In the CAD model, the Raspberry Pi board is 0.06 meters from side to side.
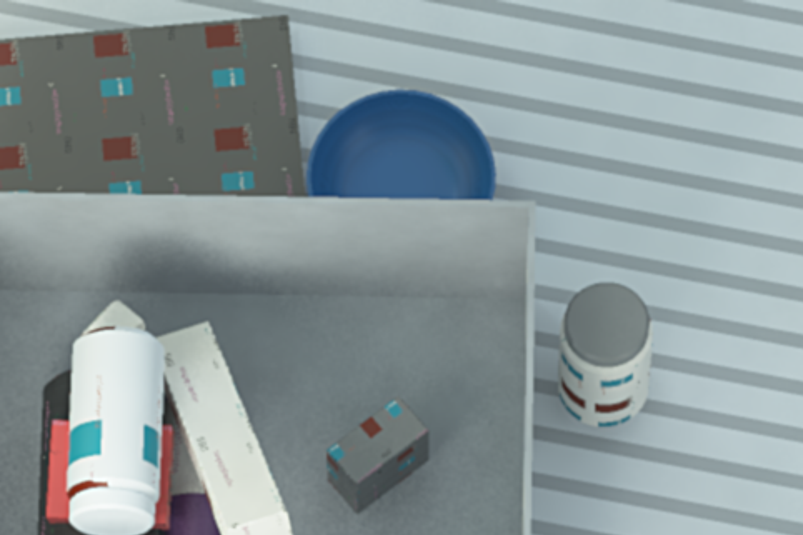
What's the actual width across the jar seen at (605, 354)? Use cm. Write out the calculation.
Distance from the camera ≈ 510.5 cm
Opposite edges: (560, 351), (650, 356)
Apparent span = √((650 - 560)² + (356 - 351)²) = 90 px
Focal length ≈ 7530 px
Physical span = distance from the camera × apparent span / focal length = 510.5 × 90 / 7530 = 6.1 cm
